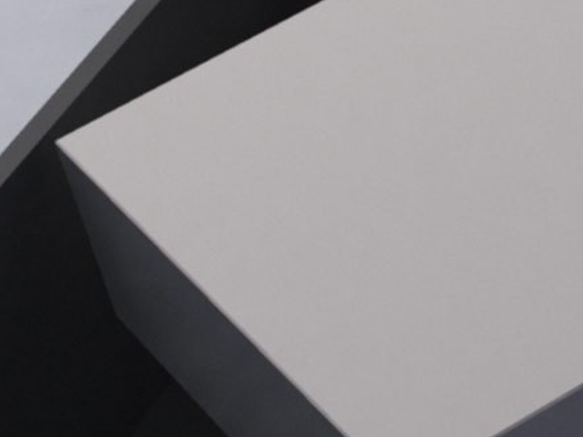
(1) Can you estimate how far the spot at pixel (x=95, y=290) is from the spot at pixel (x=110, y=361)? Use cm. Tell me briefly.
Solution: Around 5 cm.
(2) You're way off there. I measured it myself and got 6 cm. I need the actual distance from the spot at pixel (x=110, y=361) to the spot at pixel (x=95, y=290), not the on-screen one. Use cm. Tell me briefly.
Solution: Straight line: 6 cm.
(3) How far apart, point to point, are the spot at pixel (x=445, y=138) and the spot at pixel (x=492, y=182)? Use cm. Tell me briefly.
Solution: I get 4 cm.
